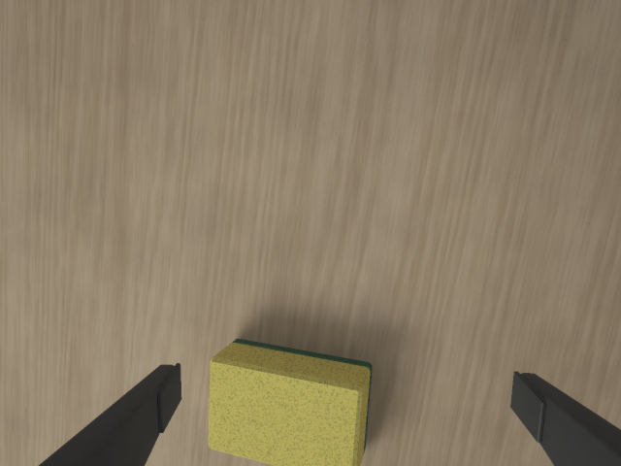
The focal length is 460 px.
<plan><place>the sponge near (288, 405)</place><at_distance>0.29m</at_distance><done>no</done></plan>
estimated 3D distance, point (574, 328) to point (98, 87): 0.316m
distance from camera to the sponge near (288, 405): 0.253m
